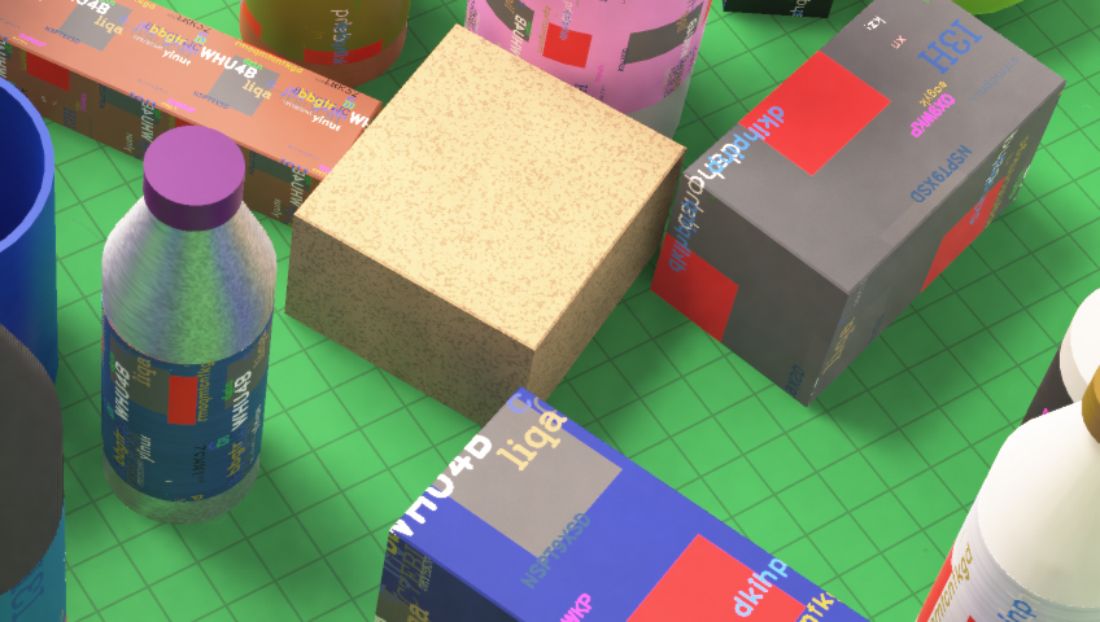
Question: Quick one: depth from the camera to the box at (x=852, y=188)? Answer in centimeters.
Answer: 98 cm

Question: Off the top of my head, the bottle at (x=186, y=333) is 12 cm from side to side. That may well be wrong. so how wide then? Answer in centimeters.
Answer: 5 cm

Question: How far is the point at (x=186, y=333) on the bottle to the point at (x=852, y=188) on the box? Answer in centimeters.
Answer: 25 cm

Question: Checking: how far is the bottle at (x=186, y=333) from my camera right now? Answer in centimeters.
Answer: 86 cm

